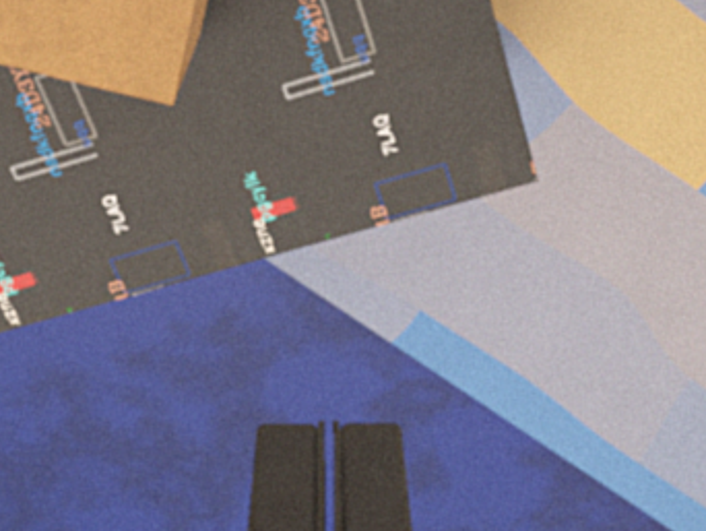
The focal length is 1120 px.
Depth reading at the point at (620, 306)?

In camera coordinates, the point at (620, 306) has a depth of 34.8 cm.

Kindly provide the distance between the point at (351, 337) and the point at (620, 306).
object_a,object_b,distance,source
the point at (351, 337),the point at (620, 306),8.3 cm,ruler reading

A straight line from the point at (351, 337) to the point at (620, 306) would be 8.3 cm long.

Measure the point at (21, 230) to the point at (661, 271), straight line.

The straight-line distance between the point at (21, 230) and the point at (661, 271) is 19.2 cm.

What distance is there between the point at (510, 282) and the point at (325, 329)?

Measured in 3D, the distance from the point at (510, 282) to the point at (325, 329) is 5.9 cm.

